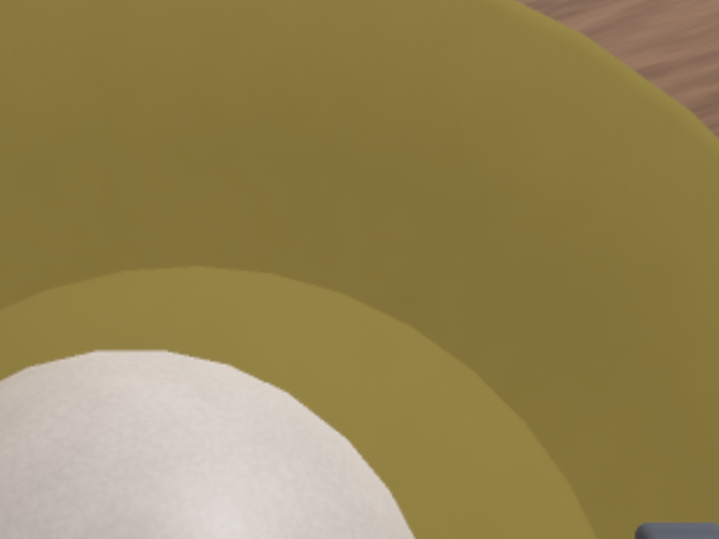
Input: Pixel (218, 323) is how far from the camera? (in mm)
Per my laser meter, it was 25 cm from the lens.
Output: 250 mm.
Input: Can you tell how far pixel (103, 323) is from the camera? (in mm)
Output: 244 mm.
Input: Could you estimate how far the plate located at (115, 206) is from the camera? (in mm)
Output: 245 mm.
